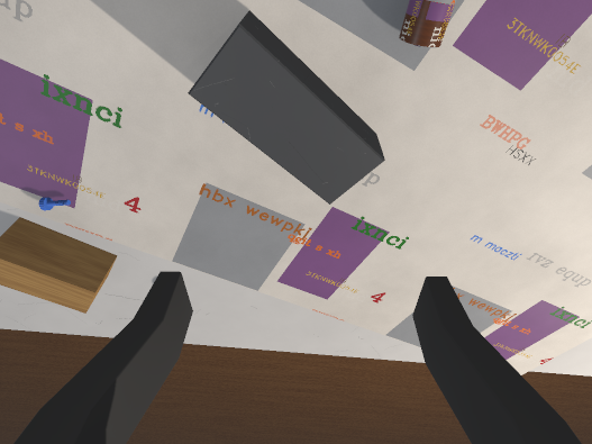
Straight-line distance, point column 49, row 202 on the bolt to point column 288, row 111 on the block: 19.4 cm.
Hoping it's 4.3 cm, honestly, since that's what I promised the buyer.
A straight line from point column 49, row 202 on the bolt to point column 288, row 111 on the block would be 19.4 cm long.
